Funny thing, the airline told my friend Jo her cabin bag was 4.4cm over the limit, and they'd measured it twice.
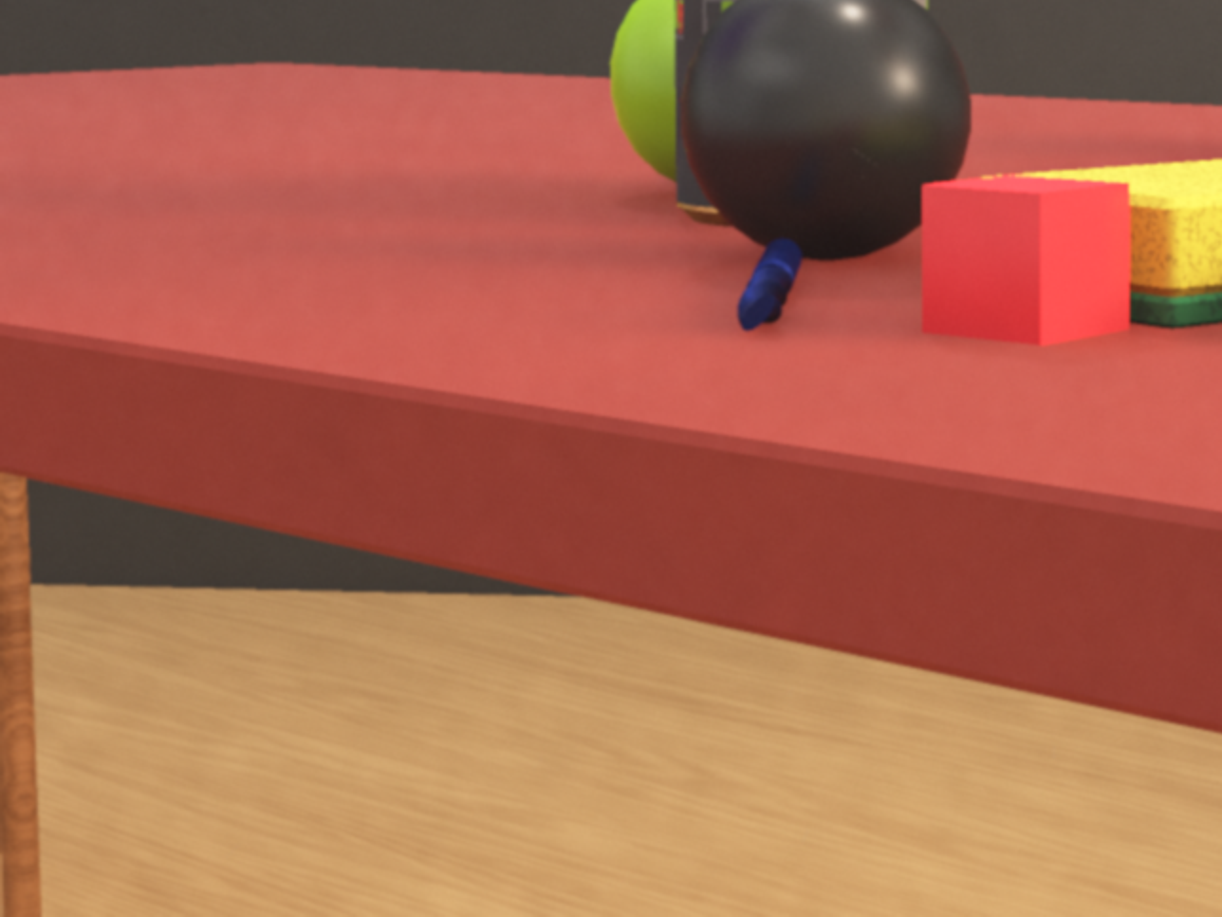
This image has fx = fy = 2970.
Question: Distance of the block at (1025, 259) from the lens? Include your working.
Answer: Actual span ≈ 3.9 cm
Edge pixels: (923, 260), (1128, 260)
Apparent span = 1128 - 923 = 205 px
Distance from the camera = focal length × actual span / apparent span = 2970 × 3.9 / 205 = 56.5 cm
